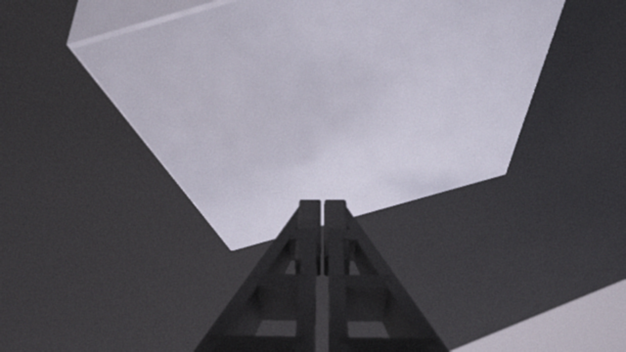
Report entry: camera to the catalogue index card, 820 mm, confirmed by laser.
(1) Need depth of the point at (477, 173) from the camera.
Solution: 156 mm
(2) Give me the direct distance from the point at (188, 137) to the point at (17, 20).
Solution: 49 mm
